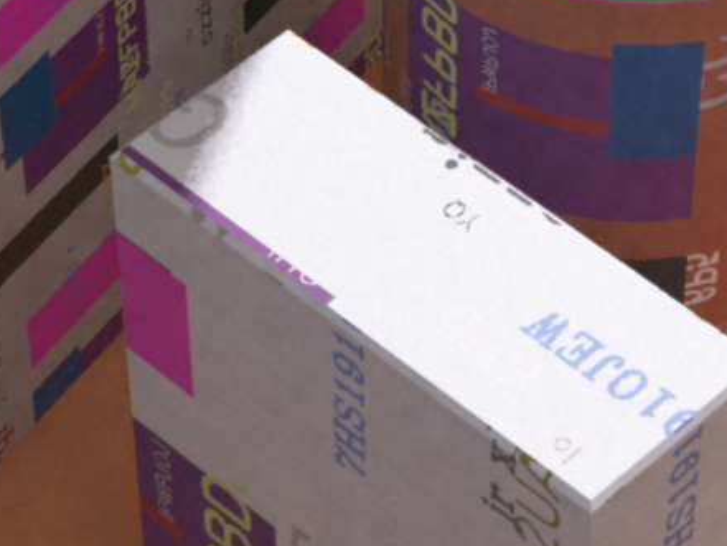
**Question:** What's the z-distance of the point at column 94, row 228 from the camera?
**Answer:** 49 cm

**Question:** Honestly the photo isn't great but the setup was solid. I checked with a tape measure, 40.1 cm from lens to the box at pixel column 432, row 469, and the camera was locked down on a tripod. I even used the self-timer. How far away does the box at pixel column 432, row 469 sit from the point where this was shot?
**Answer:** 40.1 cm

